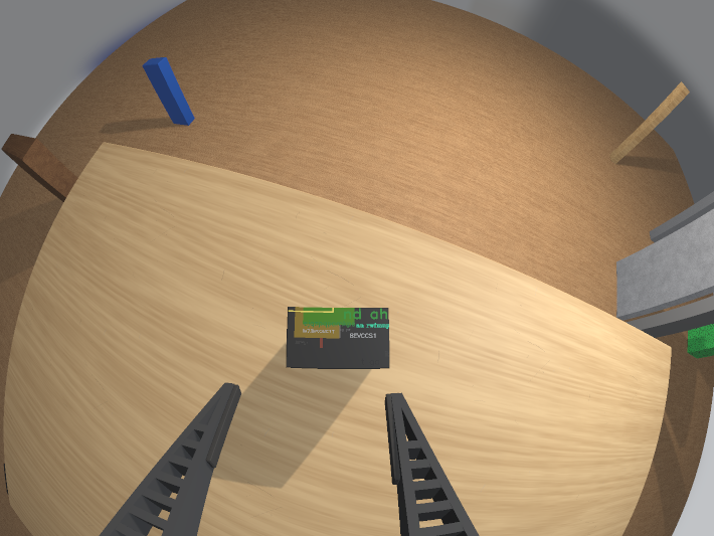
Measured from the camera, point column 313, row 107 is 1569 mm away.
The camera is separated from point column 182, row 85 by 1651 mm.
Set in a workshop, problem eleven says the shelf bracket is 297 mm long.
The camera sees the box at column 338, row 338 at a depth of 208 mm.
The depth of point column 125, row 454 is 225 mm.
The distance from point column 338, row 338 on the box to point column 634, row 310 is 1954 mm.
